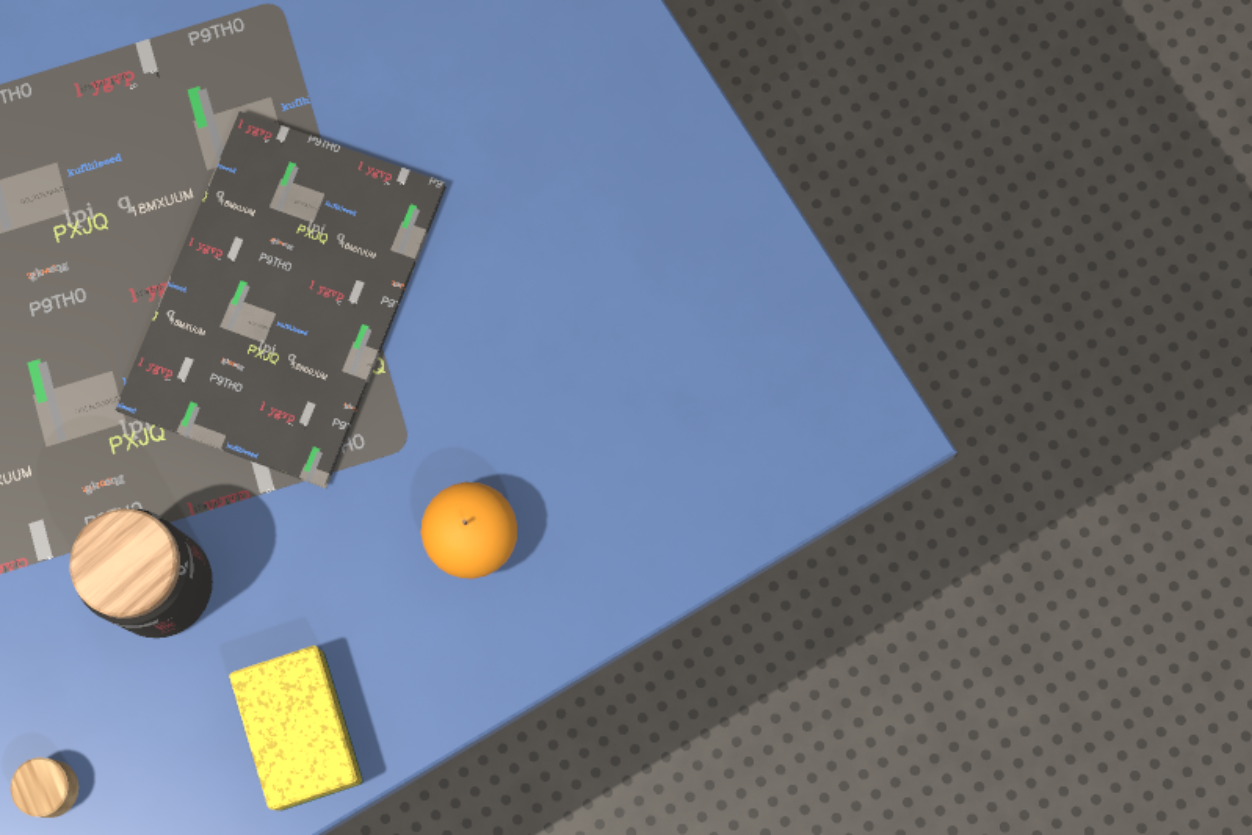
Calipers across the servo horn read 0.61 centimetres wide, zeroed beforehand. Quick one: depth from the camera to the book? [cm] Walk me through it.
Real size ≈ 15.5 cm
Edges: (179, 256), (384, 338)
Size in the image = √((384 − 179)² + (338 − 256)²) = 221 px
Focal length ≈ 2300 px
Distance = focal length × real size ÷ size in the image = 2300 × 15.5 ÷ 221 = 161.3 cm
